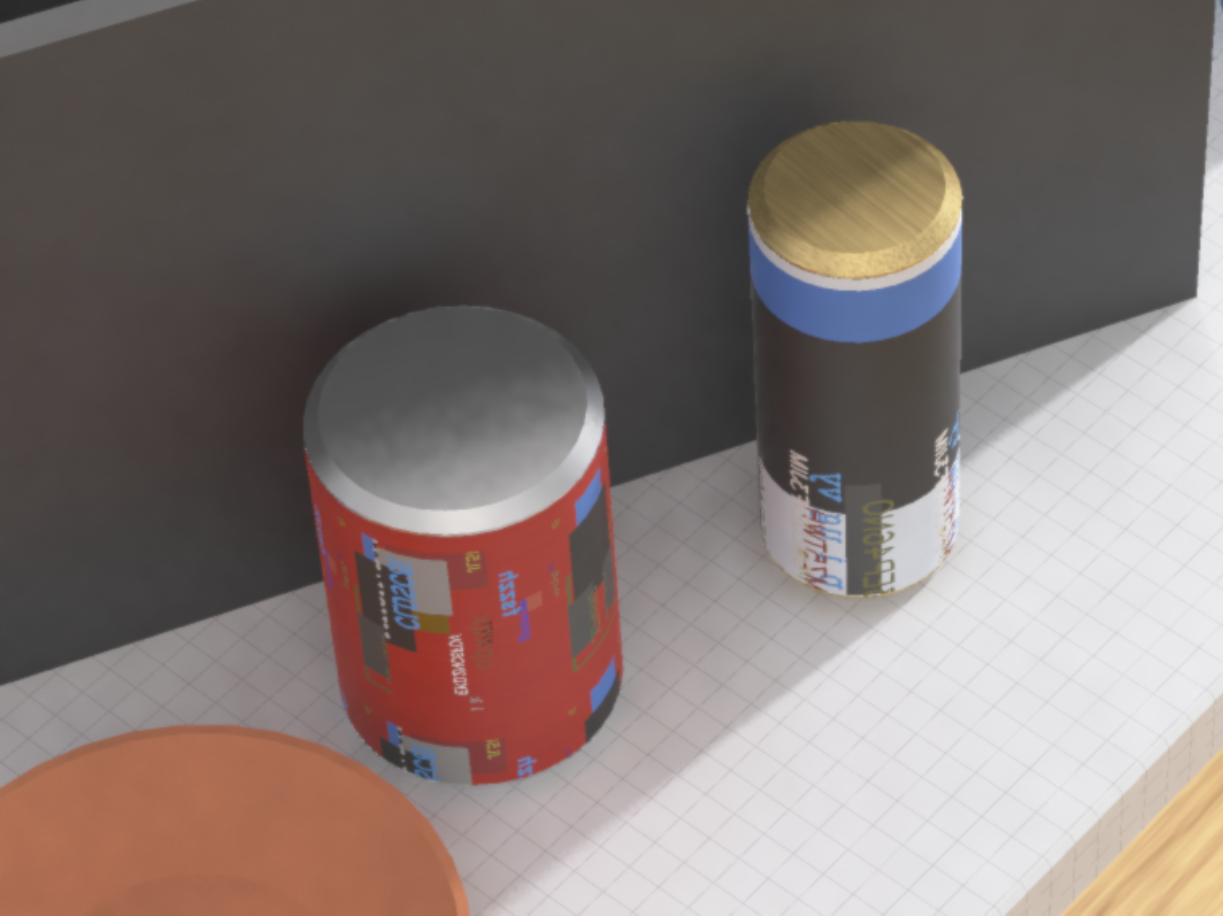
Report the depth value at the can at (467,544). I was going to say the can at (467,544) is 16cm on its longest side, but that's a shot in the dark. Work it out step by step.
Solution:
Actual size ≈ 12.6 cm
Opposite edges: (444, 306), (481, 786)
Size in the image = √((481 − 444)² + (786 − 306)²) = 481 px
Focal length ≈ 4860 px
Distance = focal length × actual size ÷ size in the image = 4860 × 12.6 ÷ 481 = 127.3 cm
